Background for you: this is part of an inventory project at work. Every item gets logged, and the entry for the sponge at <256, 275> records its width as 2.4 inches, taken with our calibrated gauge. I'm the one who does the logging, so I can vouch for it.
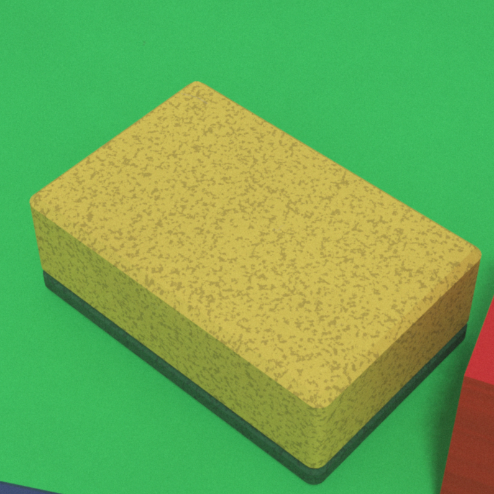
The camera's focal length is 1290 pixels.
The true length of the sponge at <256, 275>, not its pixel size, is 3.5 inches.
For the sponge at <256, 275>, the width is 2.4 inches.
